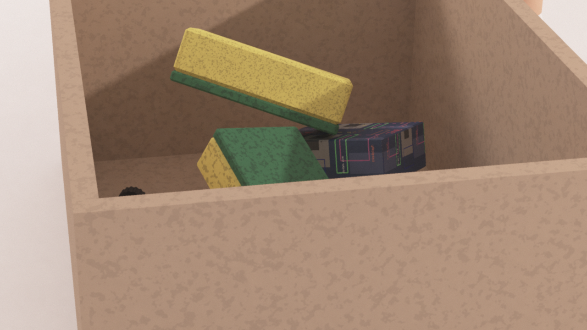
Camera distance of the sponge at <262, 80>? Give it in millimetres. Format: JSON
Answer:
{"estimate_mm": 754}
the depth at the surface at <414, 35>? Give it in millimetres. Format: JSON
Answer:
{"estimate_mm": 931}
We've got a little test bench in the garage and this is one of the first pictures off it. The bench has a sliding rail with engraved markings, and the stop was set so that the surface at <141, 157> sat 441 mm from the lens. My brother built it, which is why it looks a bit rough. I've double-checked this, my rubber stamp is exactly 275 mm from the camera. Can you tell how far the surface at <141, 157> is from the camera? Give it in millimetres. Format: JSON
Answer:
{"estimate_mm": 441}
